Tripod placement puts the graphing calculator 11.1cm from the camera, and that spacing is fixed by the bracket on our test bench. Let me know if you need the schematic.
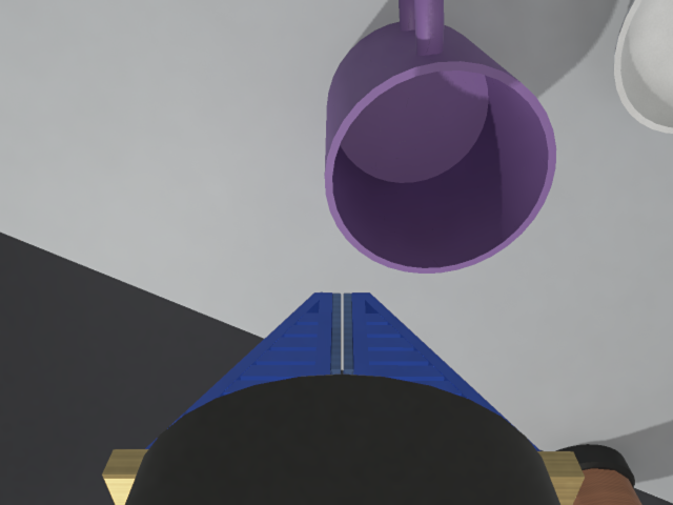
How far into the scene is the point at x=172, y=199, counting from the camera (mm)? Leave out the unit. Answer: 292
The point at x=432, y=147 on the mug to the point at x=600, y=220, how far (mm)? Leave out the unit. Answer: 122
